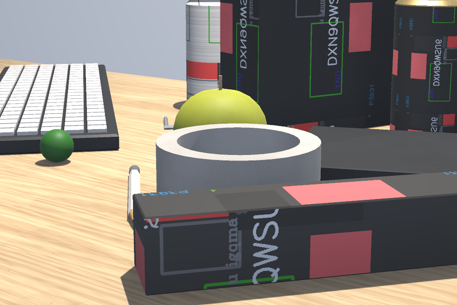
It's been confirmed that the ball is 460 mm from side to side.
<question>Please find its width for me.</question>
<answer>About 25 mm, going by the photo. Is 460 mm a typo?</answer>
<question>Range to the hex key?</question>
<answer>~780 mm</answer>
